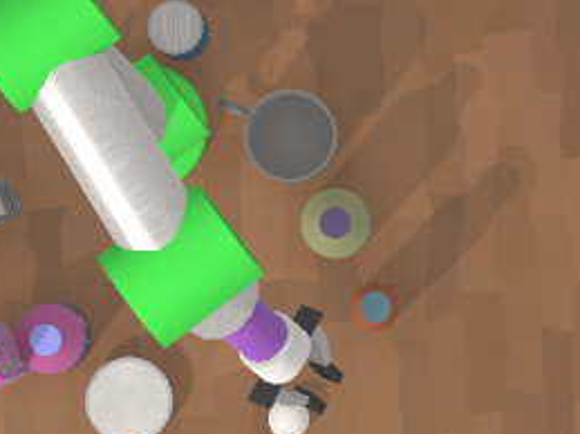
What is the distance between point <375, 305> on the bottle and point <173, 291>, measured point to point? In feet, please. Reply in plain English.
Close to 1.4 ft.

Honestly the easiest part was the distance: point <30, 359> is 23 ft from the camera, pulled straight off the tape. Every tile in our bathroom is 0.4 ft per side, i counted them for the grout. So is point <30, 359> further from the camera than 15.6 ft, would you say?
yes

